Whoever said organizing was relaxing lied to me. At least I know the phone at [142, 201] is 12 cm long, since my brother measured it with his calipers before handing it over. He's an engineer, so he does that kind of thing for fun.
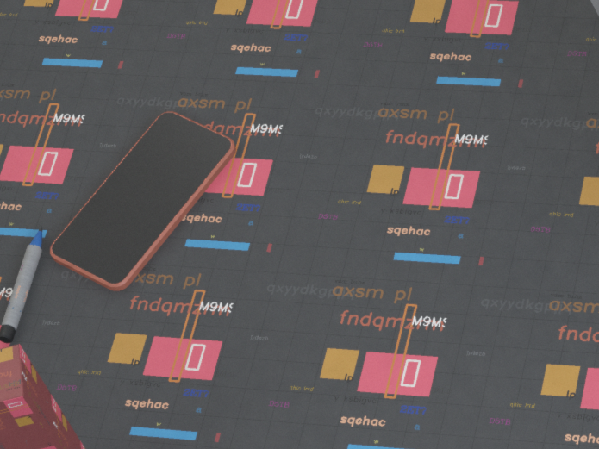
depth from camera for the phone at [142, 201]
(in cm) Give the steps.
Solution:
Actual size = 12.0 cm (as stated)
Endpoints: (82, 275), (203, 125)
Size in the image = sqrt((203 - 82)^2 + (275 - 125)^2) = 193 px
Focal length: about 2470 px
Depth = focal length * actual size / size in the image = 2470 * 12.0 / 193 = 153.6 cm
